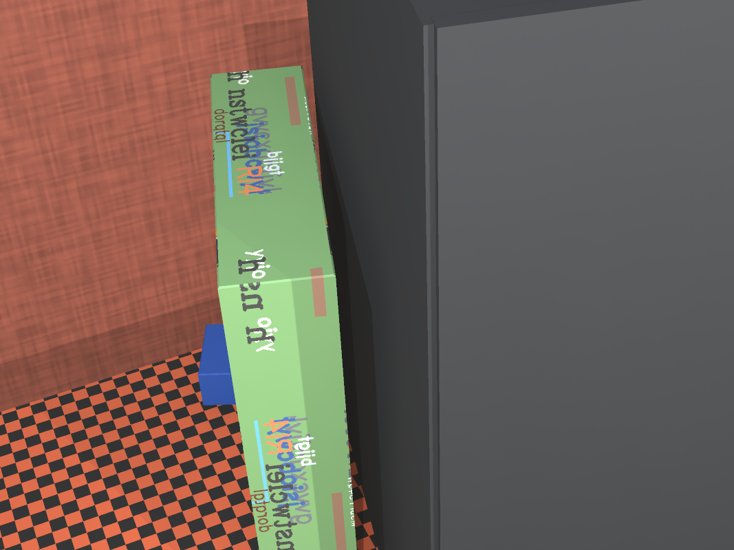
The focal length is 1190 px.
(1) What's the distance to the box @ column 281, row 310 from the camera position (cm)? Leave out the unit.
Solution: 54.3
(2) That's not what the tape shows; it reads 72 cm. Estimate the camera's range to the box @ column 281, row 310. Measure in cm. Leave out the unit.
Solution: 72
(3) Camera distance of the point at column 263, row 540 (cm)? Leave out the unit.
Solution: 85.3
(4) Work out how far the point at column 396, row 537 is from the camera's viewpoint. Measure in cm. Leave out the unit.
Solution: 87.9
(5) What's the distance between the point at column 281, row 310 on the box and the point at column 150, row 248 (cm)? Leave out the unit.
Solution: 85.7
